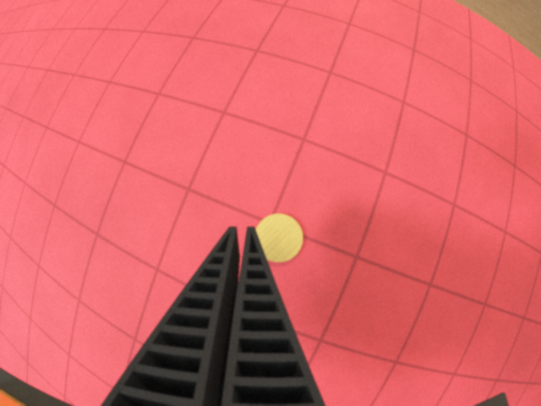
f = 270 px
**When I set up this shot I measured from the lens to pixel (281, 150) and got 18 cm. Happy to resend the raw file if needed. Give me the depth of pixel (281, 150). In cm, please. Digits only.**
18

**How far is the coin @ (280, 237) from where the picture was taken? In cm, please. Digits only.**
17

